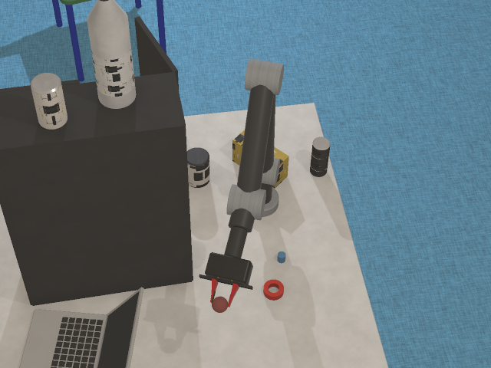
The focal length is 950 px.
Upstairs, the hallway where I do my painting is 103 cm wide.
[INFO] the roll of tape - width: 6 cm
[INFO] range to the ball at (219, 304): 229 cm
